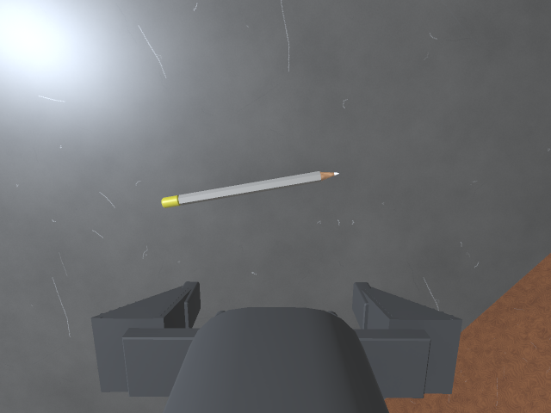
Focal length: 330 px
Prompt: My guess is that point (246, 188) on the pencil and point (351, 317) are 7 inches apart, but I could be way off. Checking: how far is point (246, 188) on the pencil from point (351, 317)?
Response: ~5.5 inches

